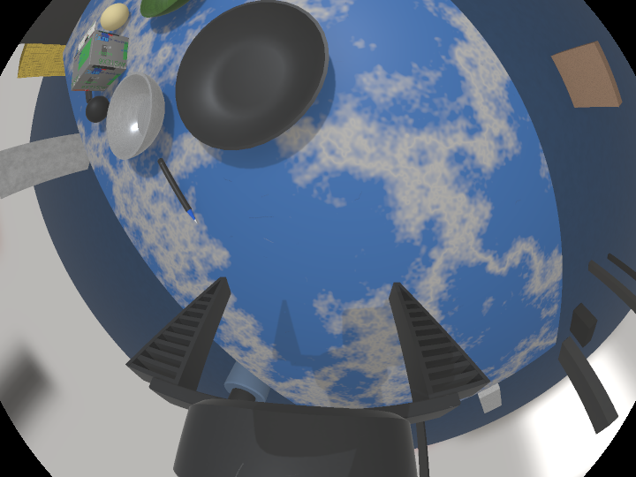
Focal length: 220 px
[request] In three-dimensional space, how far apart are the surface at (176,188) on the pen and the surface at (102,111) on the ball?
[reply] 19.9 cm
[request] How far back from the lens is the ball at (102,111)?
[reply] 17.2 cm
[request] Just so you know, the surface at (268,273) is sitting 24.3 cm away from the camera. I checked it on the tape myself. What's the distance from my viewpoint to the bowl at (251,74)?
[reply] 16.1 cm
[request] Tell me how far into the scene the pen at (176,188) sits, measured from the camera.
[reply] 21.5 cm
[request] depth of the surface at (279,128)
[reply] 16.1 cm
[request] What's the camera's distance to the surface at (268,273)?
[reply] 24.3 cm
